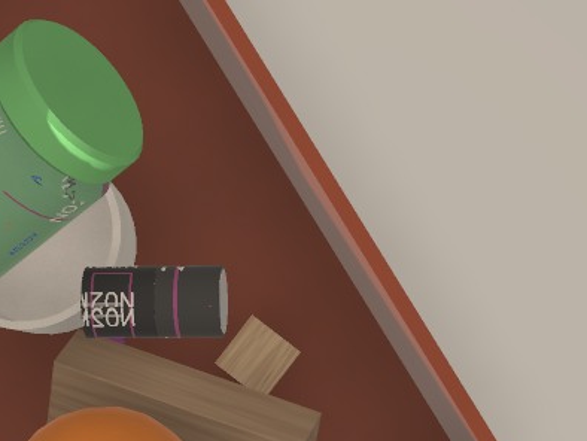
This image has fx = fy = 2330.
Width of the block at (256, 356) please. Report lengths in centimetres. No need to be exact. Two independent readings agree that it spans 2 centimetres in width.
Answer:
2
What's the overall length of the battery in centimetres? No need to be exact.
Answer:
5
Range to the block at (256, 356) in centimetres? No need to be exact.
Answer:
80
